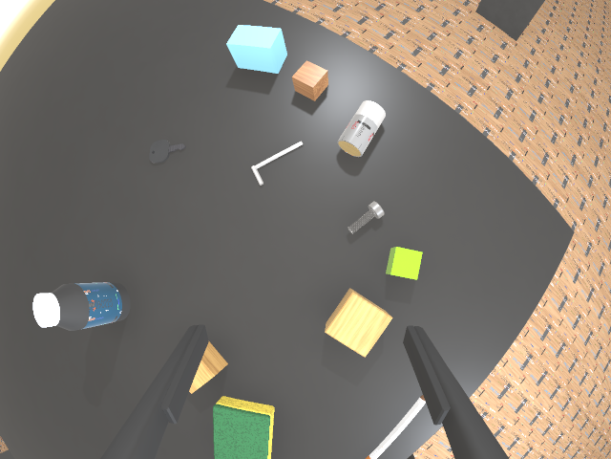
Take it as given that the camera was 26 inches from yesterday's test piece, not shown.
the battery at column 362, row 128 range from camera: 9.6 inches.
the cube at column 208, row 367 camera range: 8.8 inches.
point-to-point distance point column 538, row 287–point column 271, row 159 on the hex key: 12.3 inches.
